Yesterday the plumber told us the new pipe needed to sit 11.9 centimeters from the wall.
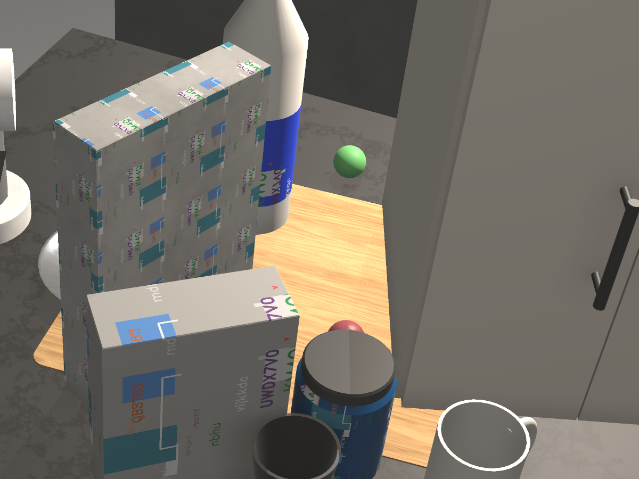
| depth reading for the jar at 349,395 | 98.6 centimeters |
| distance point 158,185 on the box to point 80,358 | 19.5 centimeters |
